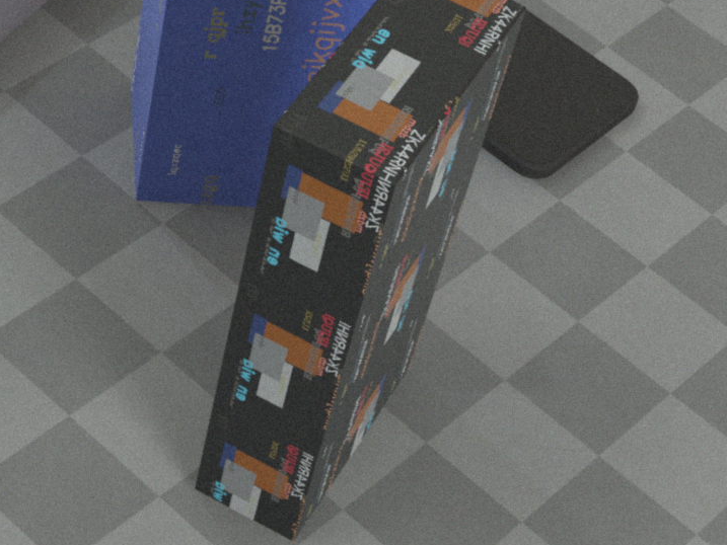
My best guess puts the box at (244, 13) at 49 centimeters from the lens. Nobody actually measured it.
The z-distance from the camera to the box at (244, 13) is 73.9 centimeters.
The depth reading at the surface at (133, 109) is 83.2 centimeters.
